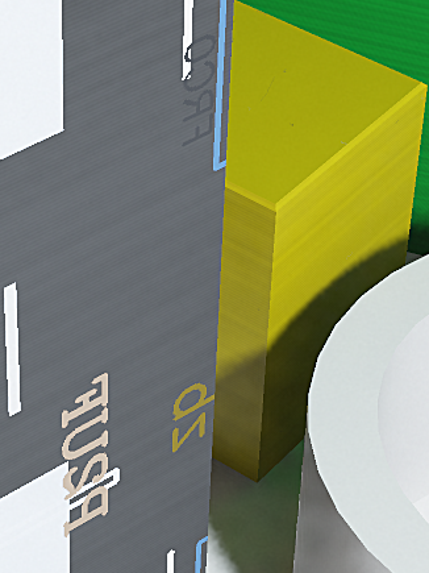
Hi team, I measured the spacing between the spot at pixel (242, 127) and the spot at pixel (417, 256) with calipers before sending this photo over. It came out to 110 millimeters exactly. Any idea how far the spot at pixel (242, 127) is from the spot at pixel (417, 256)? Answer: According to the information above, 110 millimeters.
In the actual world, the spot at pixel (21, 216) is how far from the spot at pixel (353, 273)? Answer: 198 millimeters
